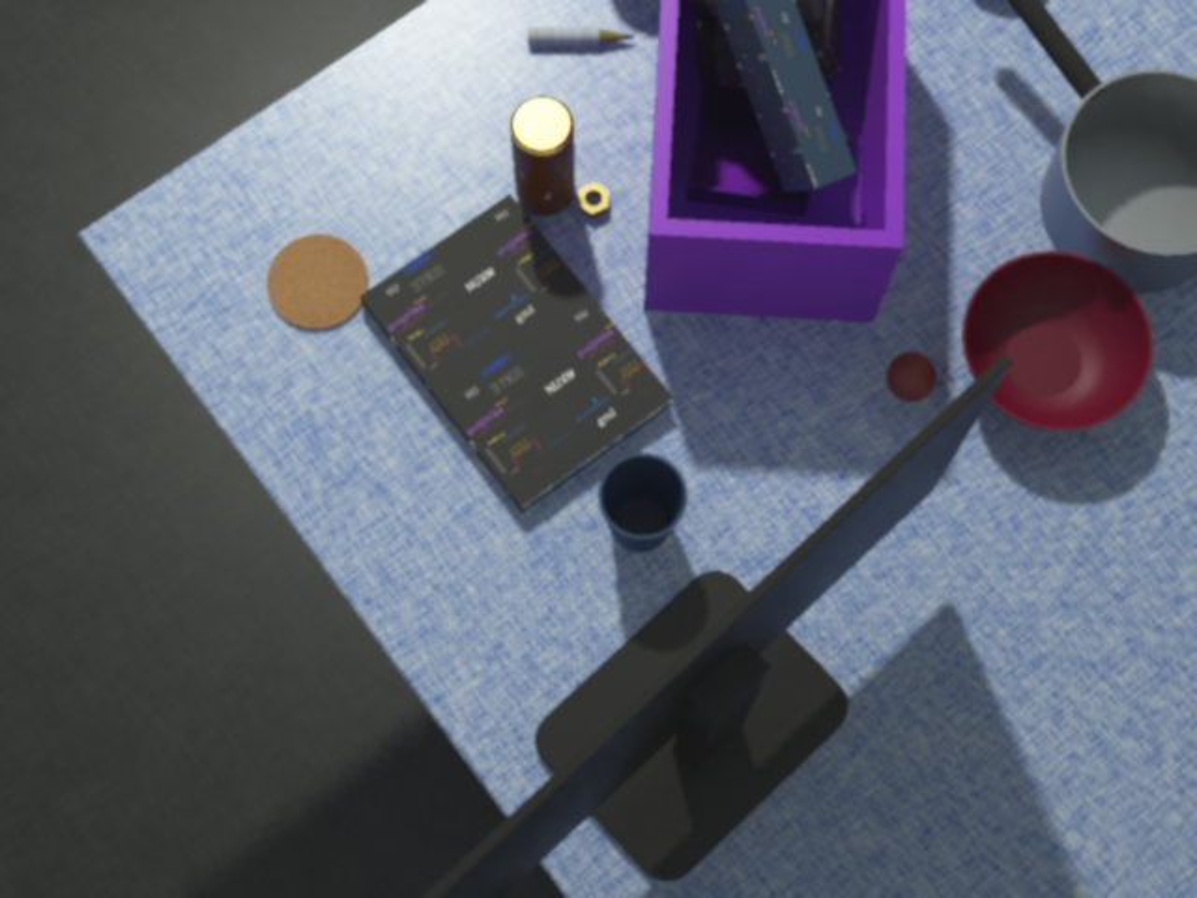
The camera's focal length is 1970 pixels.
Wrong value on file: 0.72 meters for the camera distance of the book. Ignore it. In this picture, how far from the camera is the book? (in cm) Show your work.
Physical size: about 16.0 cm
Endpoints: (442, 406), (589, 294)
Size in pixels = sqrt((589 - 442)^2 + (406 - 294)^2) = 185 px
Depth = focal length * physical size / size in pixels = 1970 * 16.0 / 185 = 170.4 cm
